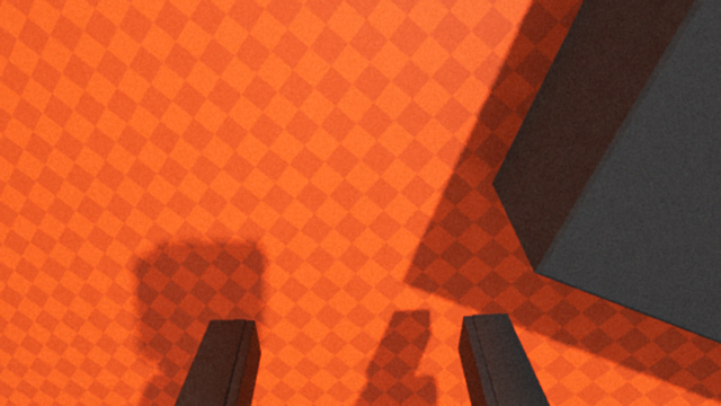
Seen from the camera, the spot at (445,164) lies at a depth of 14.3 centimeters.
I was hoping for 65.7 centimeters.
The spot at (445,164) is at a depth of 14.3 centimeters.
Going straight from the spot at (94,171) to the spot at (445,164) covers 12 centimeters.
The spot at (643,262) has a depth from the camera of 8.6 centimeters.
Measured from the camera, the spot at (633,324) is 15.5 centimeters away.
